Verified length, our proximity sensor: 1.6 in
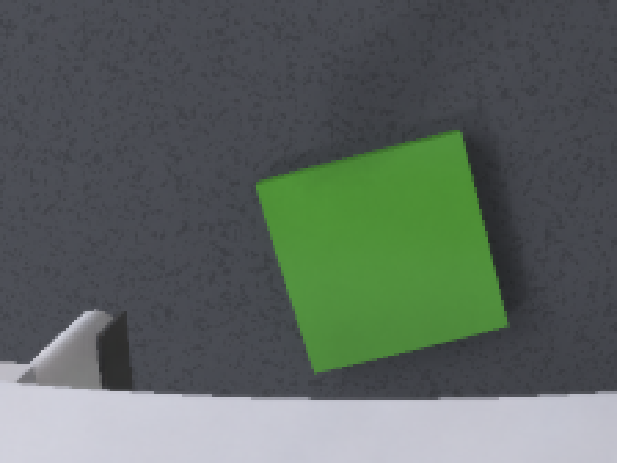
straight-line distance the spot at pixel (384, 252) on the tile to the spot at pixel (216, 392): 2.5 in.
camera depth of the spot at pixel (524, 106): 7.5 in.
